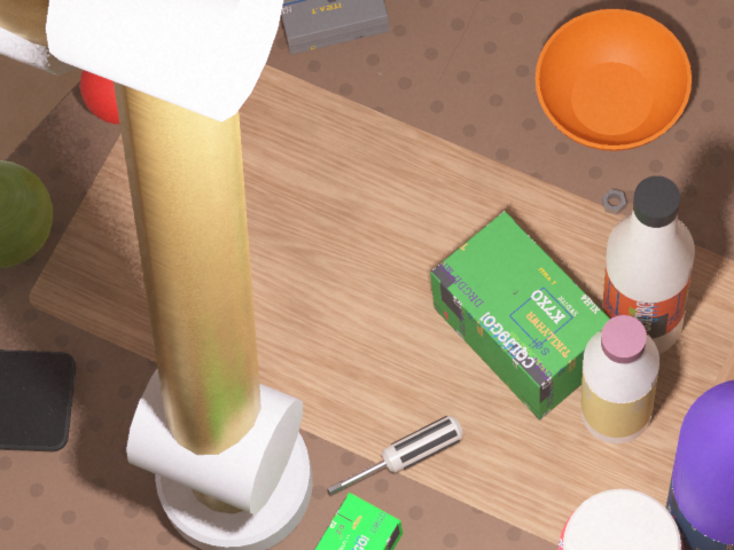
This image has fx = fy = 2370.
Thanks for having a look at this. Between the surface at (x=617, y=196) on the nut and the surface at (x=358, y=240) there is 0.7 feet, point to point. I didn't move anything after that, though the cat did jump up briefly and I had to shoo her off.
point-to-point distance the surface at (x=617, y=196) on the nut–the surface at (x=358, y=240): 0.7 feet
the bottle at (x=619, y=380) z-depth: 5.7 feet
